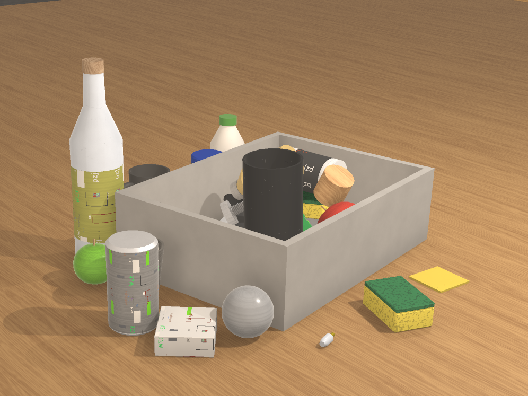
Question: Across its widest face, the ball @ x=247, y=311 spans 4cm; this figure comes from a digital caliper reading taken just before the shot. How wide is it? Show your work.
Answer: Real size = 4.0 cm (given)
Answer: 4.0 cm
